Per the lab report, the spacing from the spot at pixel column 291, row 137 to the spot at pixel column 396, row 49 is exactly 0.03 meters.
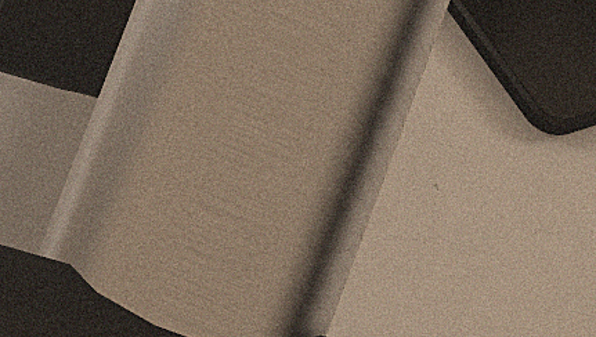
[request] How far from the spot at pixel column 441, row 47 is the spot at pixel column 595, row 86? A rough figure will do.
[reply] roughly 0.05 meters
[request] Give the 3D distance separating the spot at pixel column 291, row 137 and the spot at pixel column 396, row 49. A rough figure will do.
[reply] 0.03 meters
